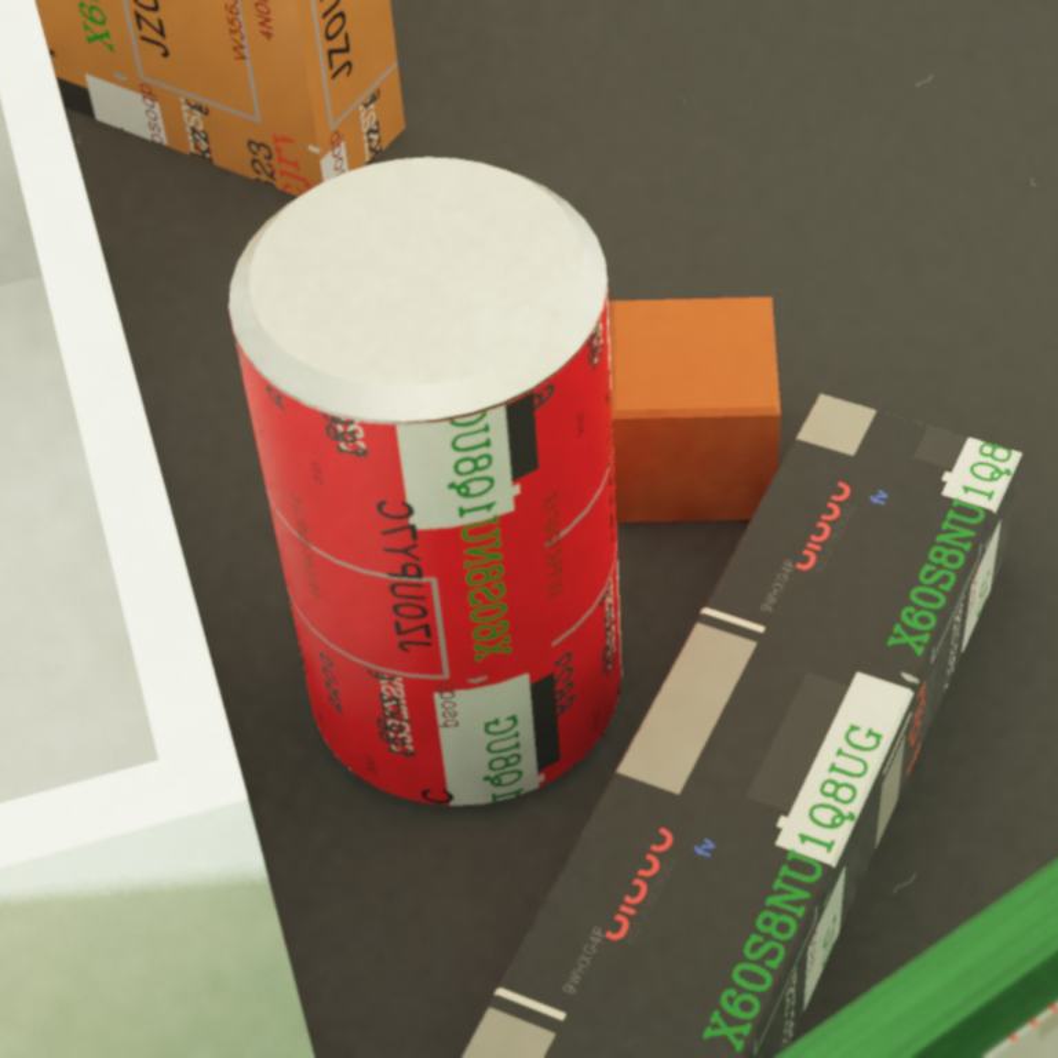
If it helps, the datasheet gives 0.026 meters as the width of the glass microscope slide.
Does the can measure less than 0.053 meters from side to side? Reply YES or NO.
NO
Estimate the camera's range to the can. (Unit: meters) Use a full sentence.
In camera coordinates, the can has a depth of 0.388 meters.
